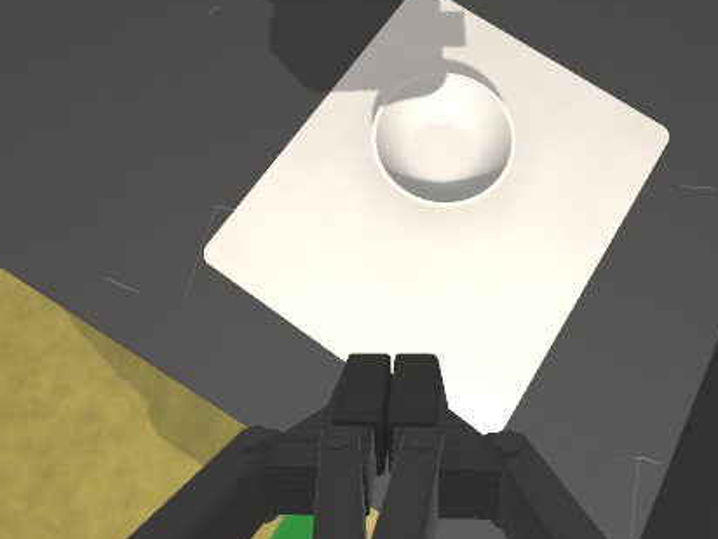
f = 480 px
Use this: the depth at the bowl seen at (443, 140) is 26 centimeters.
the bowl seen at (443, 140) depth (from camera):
26 centimeters
